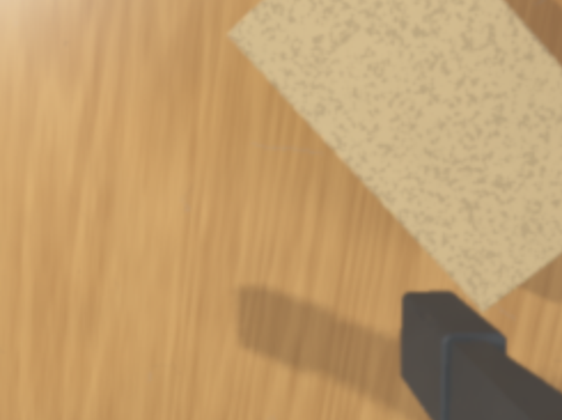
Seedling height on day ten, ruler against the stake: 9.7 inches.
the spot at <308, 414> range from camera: 10.4 inches
